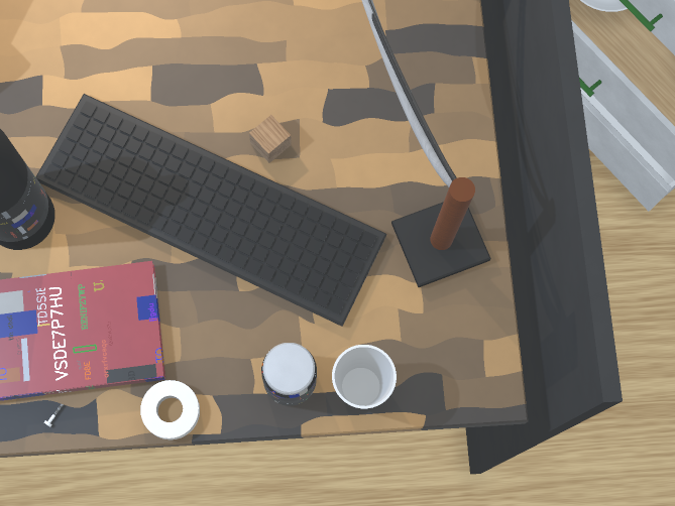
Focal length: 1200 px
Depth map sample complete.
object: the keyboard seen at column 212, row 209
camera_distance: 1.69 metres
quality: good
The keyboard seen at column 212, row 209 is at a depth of 1.69 metres.
